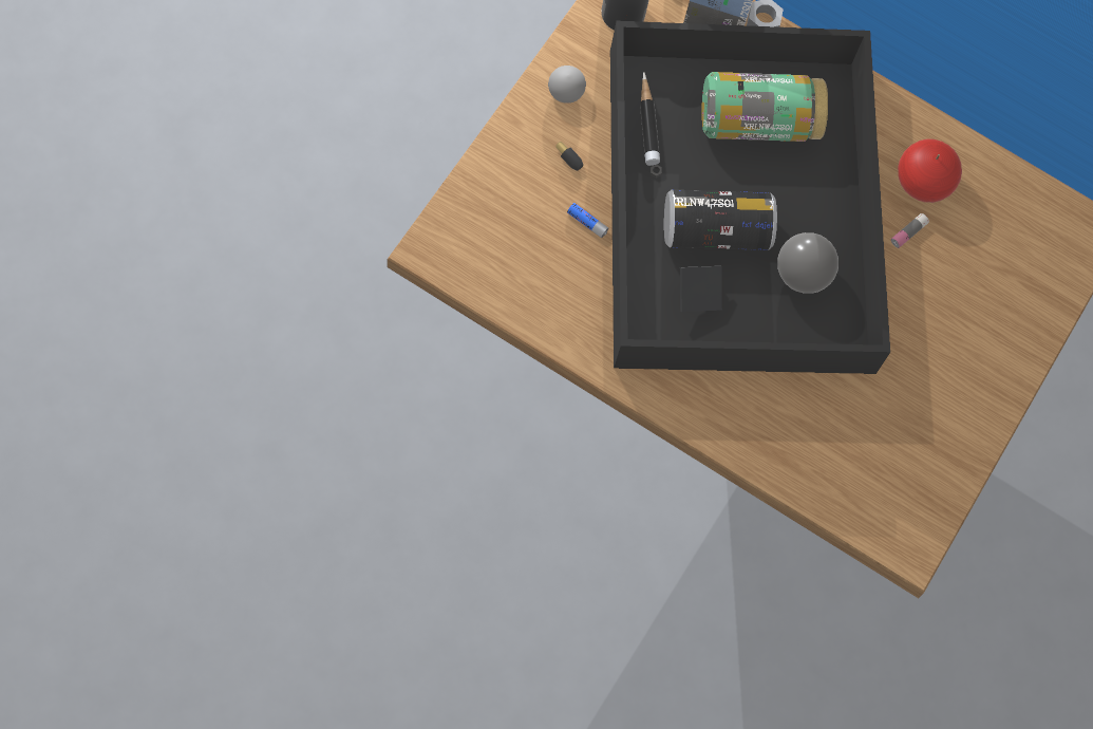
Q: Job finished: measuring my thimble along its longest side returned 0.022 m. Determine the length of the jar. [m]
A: 0.14
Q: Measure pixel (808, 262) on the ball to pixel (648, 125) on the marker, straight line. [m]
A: 0.26
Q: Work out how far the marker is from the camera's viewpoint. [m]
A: 2.48
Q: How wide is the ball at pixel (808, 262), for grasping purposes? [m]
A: 0.07
